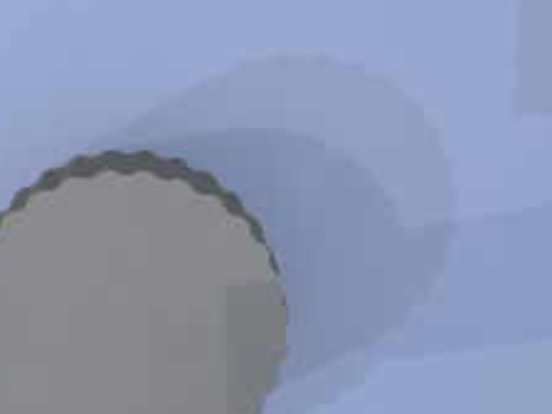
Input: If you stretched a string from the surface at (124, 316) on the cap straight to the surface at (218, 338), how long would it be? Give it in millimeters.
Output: 15 millimeters
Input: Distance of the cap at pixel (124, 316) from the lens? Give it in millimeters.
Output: 164 millimeters
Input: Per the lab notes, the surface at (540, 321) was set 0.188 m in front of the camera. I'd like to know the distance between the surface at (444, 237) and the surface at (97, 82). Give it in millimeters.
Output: 64 millimeters
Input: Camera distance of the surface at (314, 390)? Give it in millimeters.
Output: 187 millimeters
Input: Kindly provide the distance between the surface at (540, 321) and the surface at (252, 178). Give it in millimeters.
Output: 56 millimeters
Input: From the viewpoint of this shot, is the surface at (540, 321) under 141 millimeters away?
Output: nope
